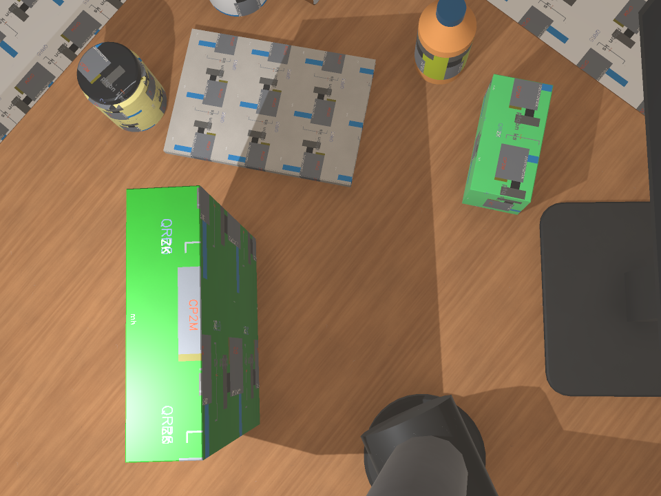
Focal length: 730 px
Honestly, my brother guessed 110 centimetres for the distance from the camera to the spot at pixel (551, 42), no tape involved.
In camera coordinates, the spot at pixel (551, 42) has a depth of 170.8 centimetres.
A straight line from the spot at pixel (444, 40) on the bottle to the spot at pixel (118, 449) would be 58.5 centimetres long.
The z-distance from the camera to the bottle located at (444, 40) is 77.9 centimetres.
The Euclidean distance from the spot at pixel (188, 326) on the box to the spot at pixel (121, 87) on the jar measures 34 centimetres.
